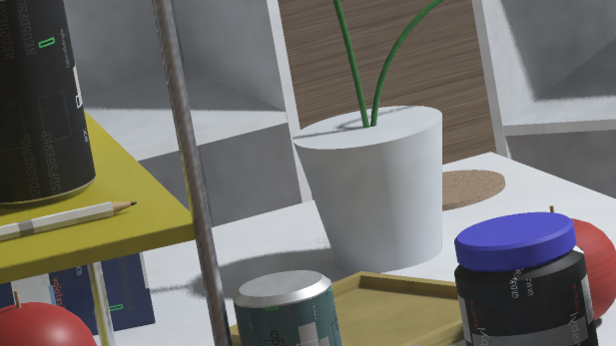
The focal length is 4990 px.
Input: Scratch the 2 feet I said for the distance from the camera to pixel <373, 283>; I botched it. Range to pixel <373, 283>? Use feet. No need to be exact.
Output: Approximately 10 feet.
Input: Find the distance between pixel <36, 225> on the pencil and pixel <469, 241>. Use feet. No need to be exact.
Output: ~1 foot
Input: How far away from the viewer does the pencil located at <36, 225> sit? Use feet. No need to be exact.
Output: Depth: 9 feet.
